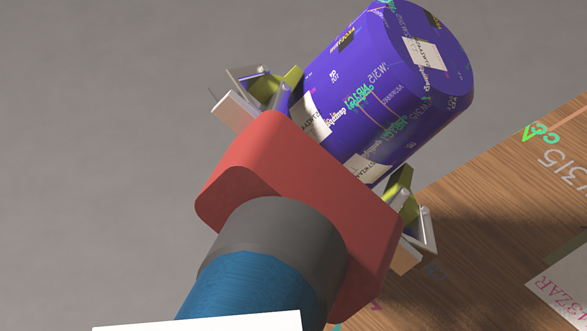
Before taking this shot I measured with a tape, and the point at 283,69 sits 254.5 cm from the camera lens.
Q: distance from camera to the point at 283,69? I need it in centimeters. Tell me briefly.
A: Using the given value, 254.5 centimeters.
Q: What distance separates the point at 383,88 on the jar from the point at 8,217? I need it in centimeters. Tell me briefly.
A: It comes to 154.2 centimeters.
